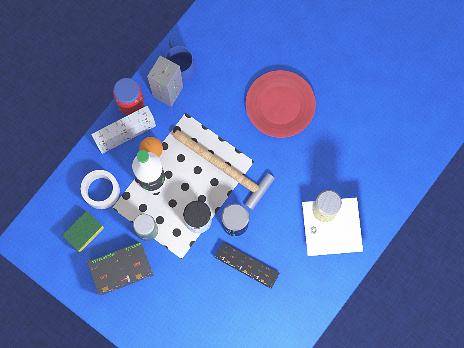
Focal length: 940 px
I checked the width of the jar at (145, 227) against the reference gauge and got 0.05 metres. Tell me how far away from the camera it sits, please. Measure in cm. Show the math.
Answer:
True size ≈ 5.0 cm, as given
Opposite edges: (135, 232), (155, 222)
Size in pixels = √((155 − 135)² + (232 − 222)²) = 22 px
Depth = focal length × true size / size in pixels = 940 × 5.0 / 22 = 213.6 cm
